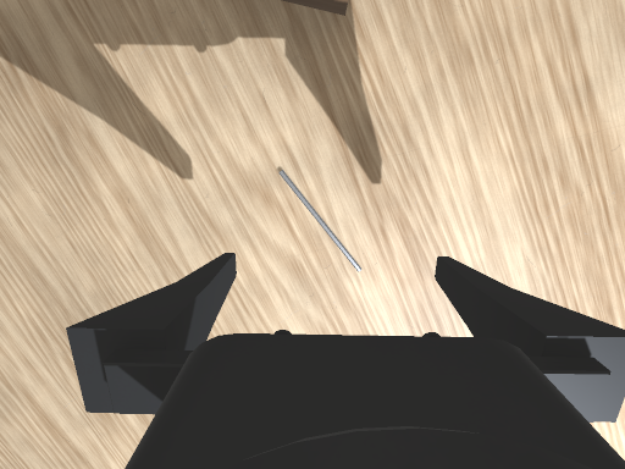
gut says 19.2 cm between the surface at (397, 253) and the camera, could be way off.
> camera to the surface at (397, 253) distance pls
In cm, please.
20.3
